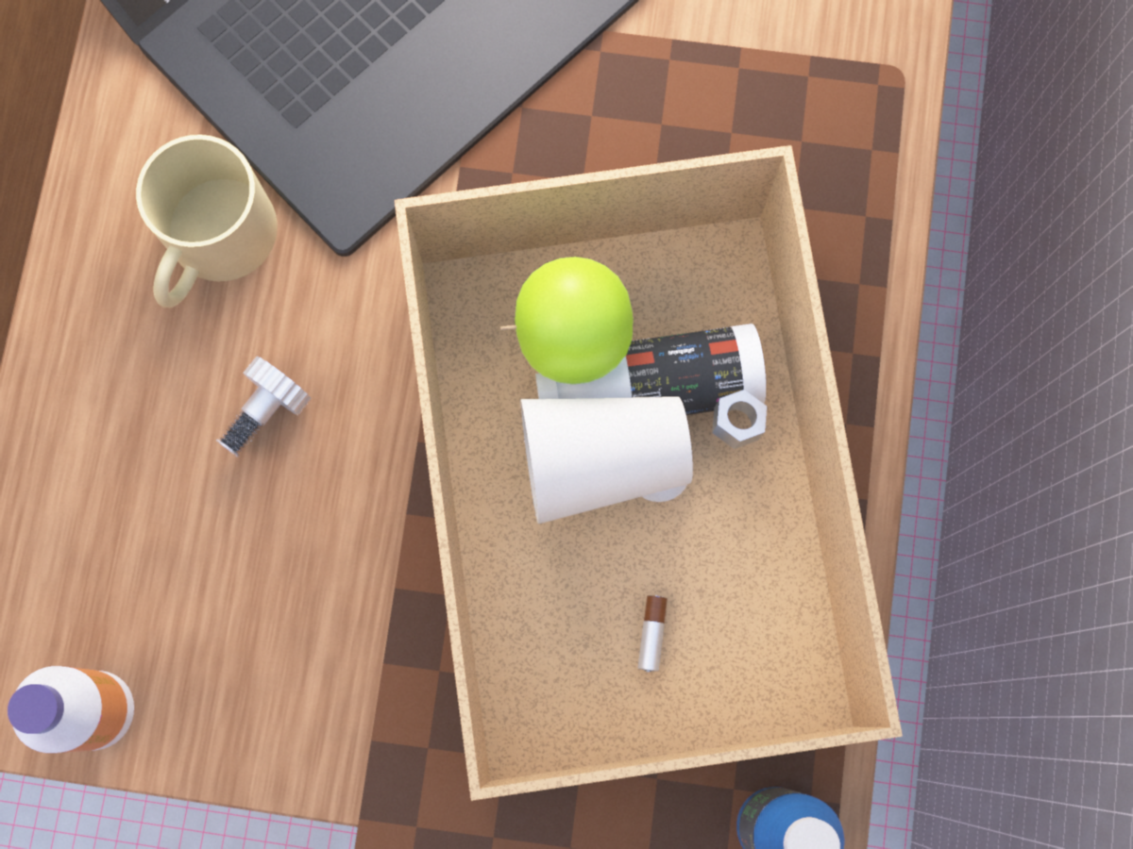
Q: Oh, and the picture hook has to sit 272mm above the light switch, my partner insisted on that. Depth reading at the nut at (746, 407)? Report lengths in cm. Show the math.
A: Actual size: about 3.7 cm
Endpoints: (717, 402), (761, 436)
Size in the image = sqrt((761 - 717)^2 + (436 - 402)^2) = 56 px
Focal length: about 1440 px
Depth = focal length * actual size / size in the image = 1440 * 3.7 / 56 = 95.1 cm
